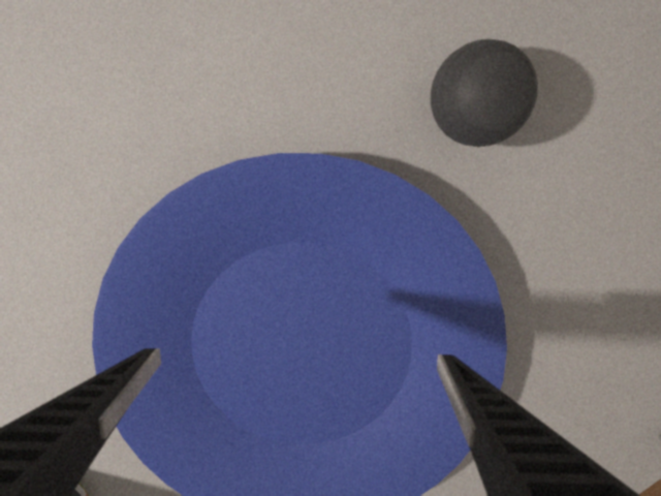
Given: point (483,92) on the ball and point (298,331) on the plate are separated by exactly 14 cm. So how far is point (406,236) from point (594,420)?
approximately 15.6 cm
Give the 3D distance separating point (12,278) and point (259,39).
approximately 17.1 cm
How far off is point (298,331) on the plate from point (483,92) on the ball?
14 cm
